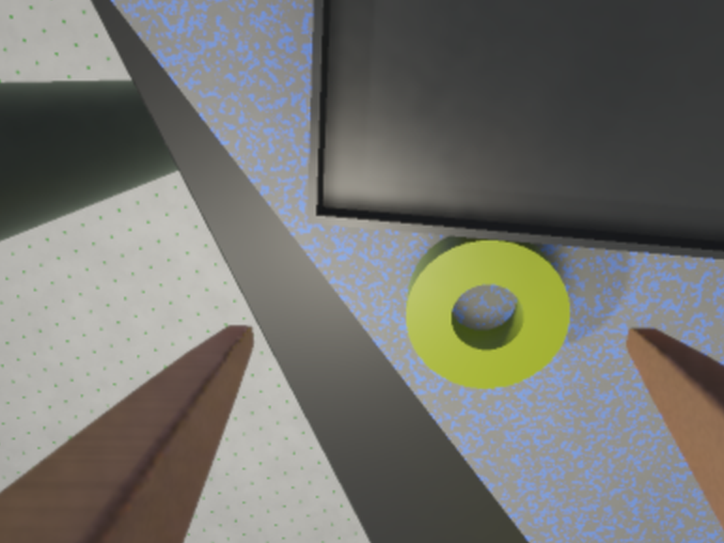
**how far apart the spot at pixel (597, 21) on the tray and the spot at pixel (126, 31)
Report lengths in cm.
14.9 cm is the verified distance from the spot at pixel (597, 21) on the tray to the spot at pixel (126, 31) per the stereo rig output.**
14.9 cm.

